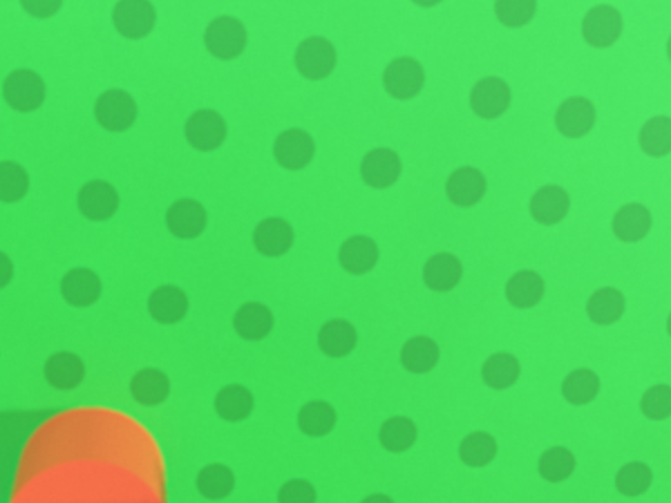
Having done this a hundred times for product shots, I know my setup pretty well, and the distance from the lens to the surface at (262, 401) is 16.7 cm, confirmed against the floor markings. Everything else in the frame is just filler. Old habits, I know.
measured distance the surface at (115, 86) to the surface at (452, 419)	6.6 cm
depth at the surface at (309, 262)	16.4 cm
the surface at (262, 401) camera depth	16.7 cm
